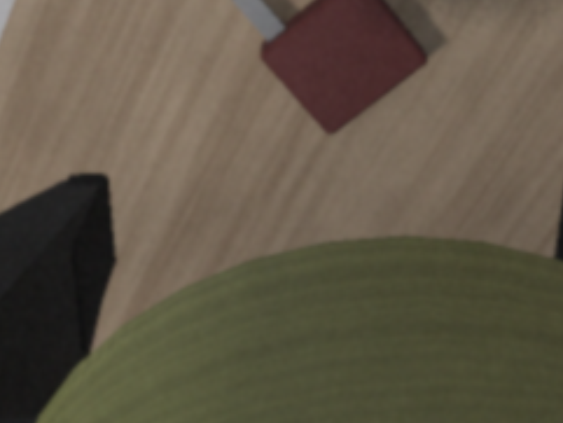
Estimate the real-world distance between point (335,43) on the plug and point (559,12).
6.9 cm
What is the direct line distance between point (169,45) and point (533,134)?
11.6 cm
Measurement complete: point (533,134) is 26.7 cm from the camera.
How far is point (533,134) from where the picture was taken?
26.7 cm
